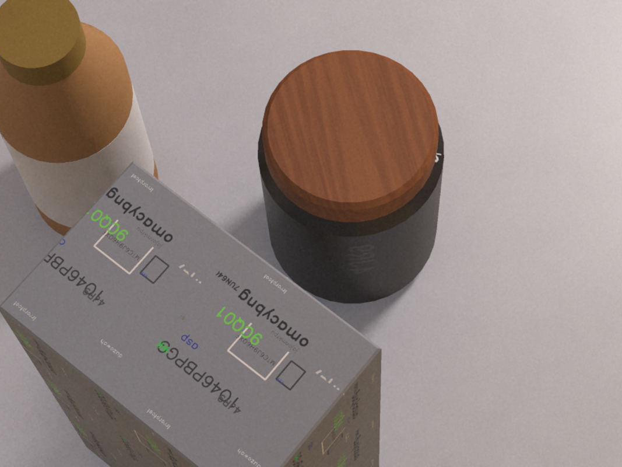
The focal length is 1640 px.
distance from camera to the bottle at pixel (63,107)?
56.8 centimetres
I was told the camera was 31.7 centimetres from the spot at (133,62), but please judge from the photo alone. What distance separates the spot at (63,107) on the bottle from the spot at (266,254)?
12.5 centimetres
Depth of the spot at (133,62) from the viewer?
69.3 centimetres
